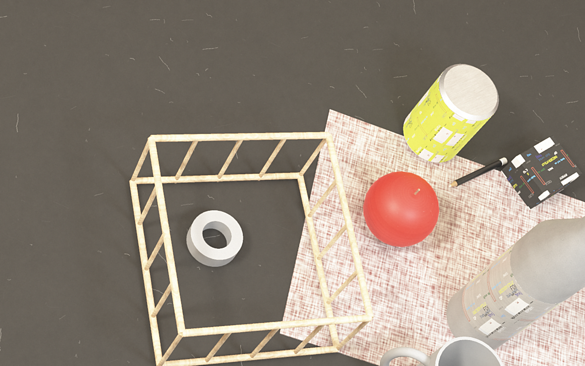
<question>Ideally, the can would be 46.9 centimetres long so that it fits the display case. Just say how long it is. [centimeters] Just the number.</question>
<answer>12.5</answer>
